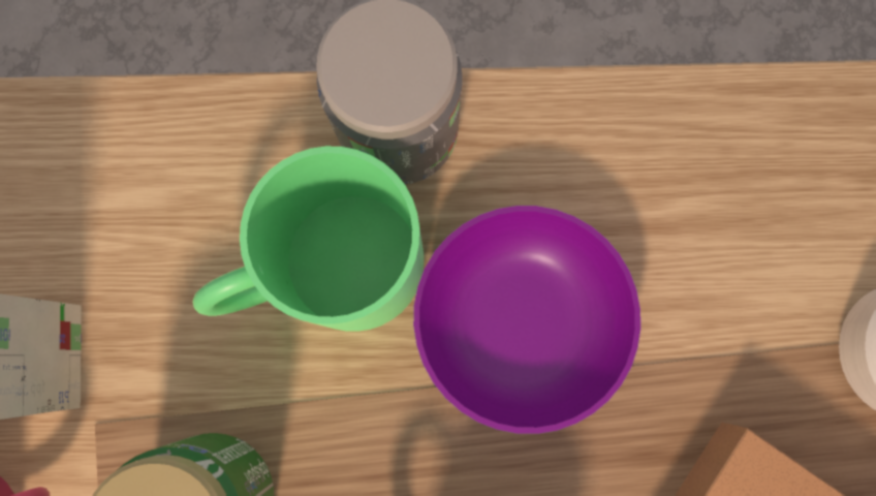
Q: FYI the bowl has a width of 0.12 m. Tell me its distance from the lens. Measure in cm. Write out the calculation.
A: Real span = 12.0 cm (as stated)
Opposite edges: (413, 319), (639, 319)
Apparent span = 639 - 413 = 226 px
Focal length ~ 800 px
Depth = focal length * real span / apparent span = 800 * 12.0 / 226 = 42.5 cm
